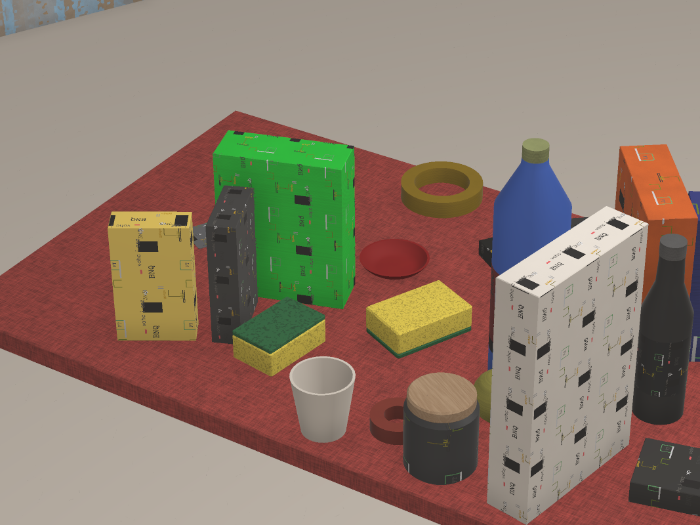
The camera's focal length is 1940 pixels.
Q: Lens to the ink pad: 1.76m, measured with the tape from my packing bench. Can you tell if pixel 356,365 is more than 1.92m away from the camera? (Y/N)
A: Y
